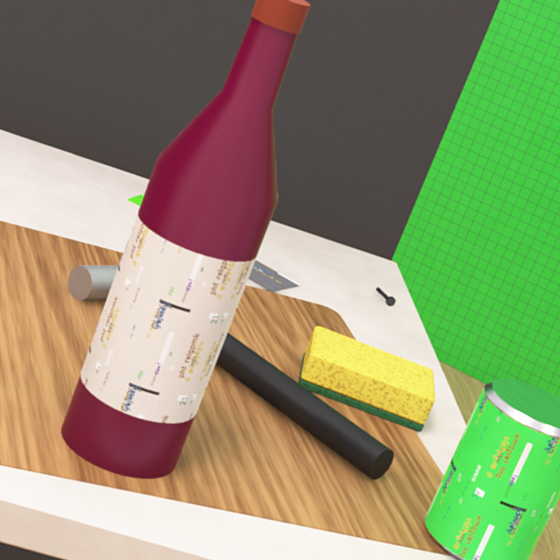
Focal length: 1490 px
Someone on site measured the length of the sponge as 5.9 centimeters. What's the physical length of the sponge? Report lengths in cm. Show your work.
True span = 5.9 cm (from the question)
So the length is 5.9 cm.
